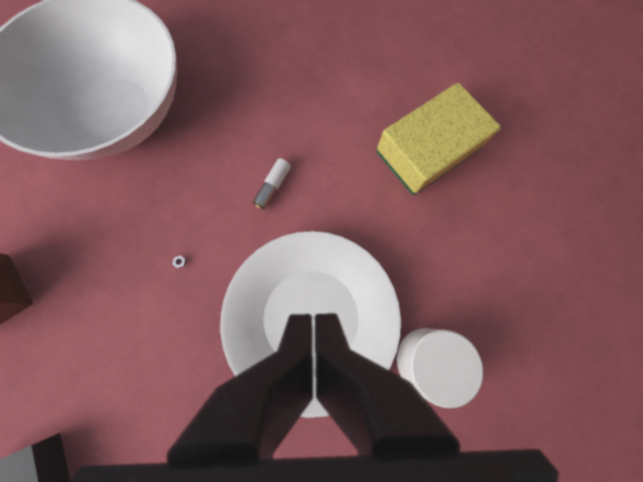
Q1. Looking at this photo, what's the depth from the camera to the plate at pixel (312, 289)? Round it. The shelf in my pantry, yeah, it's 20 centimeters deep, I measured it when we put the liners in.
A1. 28 centimeters

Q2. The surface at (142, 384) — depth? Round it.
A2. 26 centimeters

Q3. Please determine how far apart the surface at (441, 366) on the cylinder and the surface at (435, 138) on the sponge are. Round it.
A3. 19 centimeters

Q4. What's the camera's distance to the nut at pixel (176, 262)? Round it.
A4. 28 centimeters

